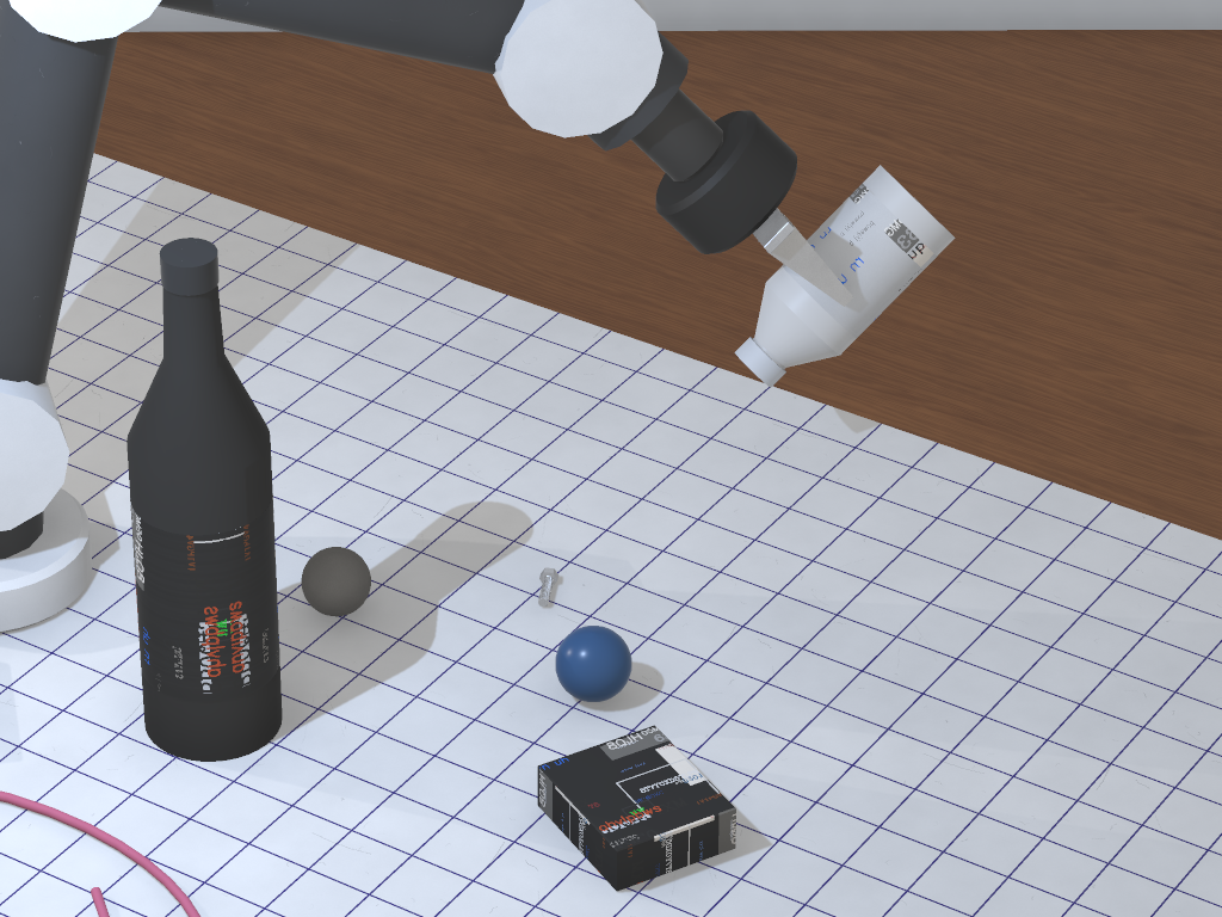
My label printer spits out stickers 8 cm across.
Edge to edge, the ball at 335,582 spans 4 cm.
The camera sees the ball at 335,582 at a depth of 254 cm.
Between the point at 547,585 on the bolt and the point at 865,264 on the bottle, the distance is 26 cm.
